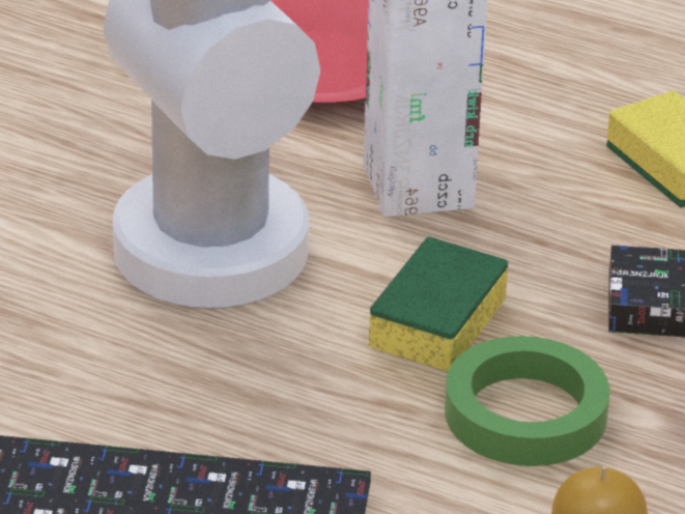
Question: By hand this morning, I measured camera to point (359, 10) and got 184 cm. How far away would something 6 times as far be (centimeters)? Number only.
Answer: 1104

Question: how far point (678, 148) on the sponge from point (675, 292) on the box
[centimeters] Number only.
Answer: 14

